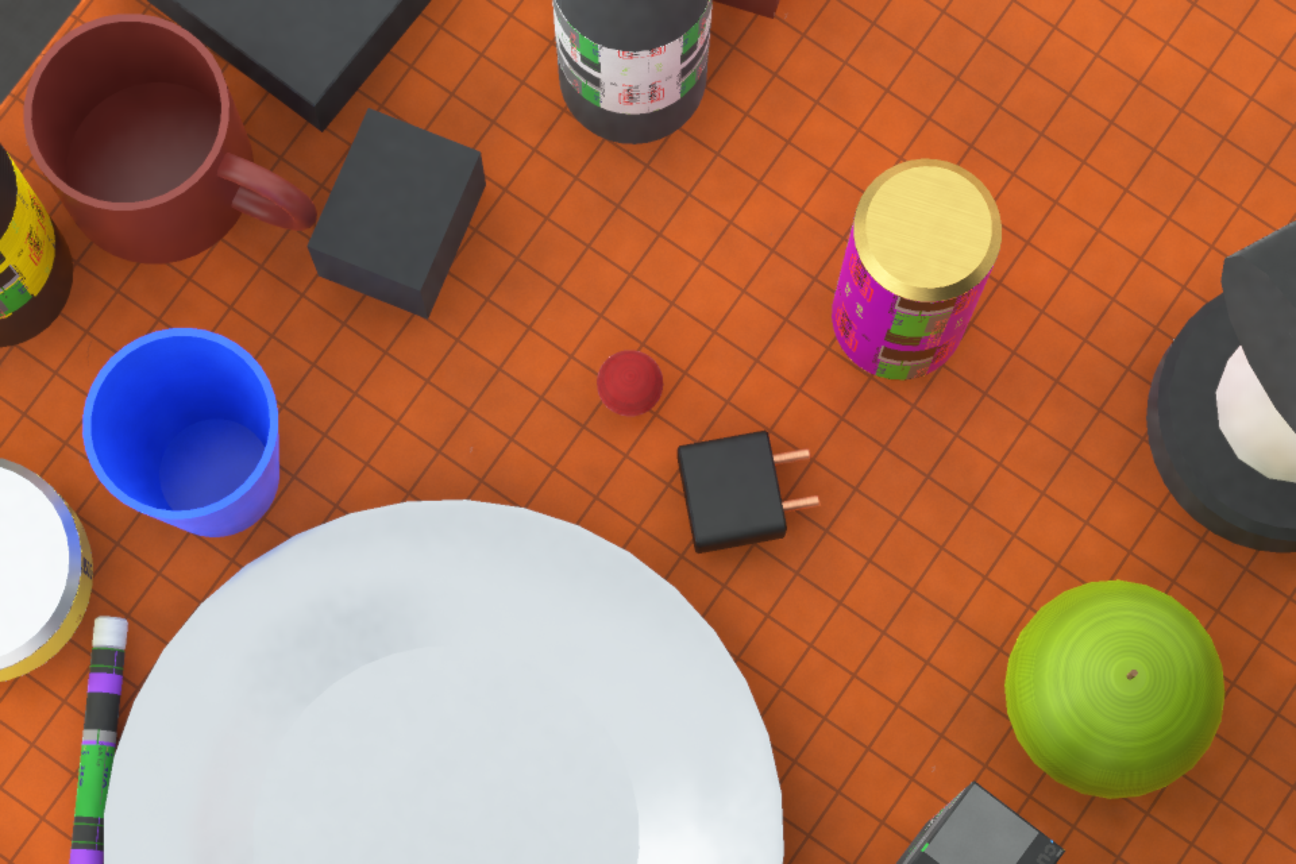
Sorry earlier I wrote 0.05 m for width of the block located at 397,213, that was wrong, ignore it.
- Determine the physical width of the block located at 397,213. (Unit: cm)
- 5.6 cm
